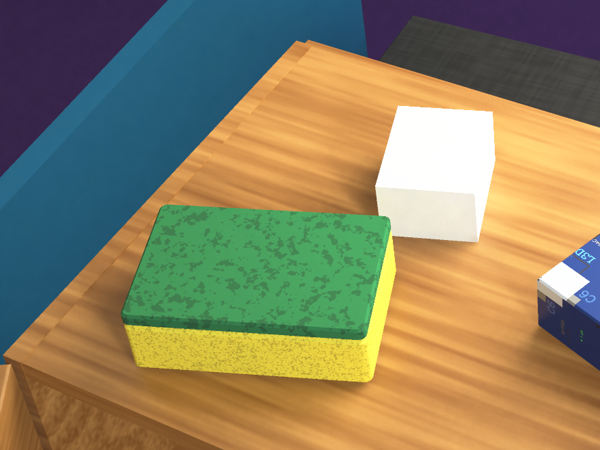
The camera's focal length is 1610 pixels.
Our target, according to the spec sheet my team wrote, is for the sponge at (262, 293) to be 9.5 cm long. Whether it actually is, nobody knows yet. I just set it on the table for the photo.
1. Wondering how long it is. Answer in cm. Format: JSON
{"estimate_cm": 10.3}
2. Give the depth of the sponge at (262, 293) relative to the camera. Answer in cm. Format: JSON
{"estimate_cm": 63.1}
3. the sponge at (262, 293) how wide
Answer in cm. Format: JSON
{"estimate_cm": 6.9}
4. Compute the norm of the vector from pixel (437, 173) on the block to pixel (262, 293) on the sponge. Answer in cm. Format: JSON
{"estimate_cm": 9.6}
